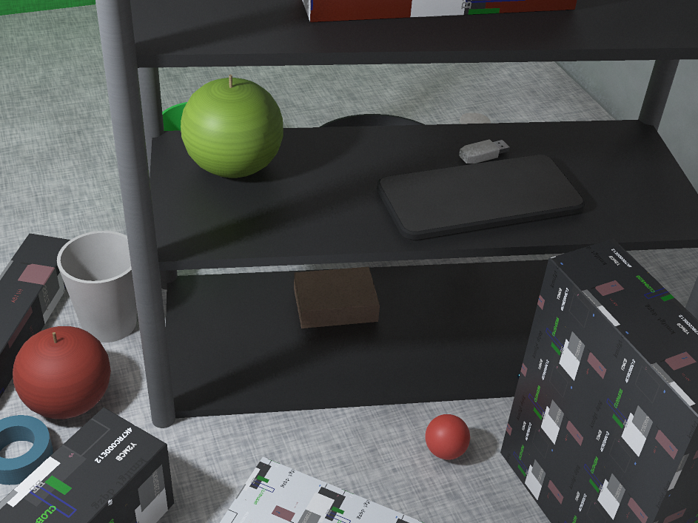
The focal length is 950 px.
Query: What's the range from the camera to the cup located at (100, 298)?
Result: The distance between the lens and the cup located at (100, 298) is 32.1 inches.
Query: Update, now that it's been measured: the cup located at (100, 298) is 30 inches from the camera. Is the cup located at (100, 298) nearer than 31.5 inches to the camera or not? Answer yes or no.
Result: yes
